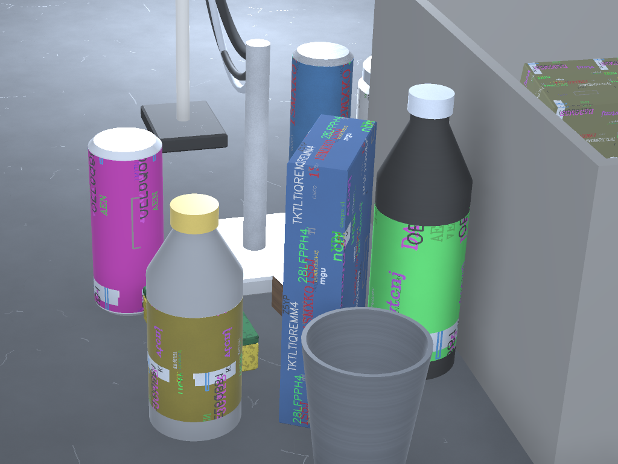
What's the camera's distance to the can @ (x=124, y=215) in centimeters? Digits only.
94.3
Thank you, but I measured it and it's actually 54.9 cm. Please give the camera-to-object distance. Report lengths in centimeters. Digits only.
54.9
